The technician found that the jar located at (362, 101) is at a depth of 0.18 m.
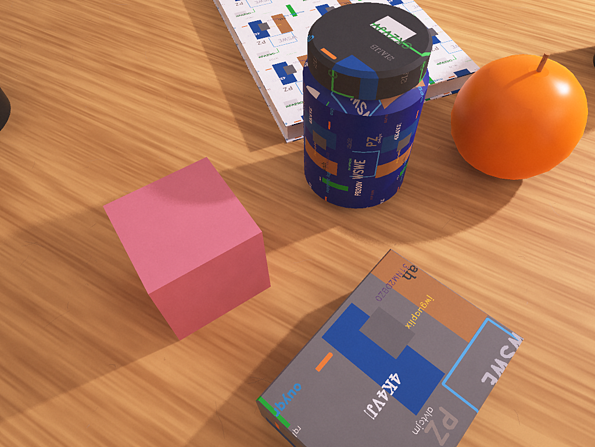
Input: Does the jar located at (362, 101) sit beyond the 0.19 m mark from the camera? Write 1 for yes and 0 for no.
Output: 0
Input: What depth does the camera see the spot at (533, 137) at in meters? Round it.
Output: 0.21
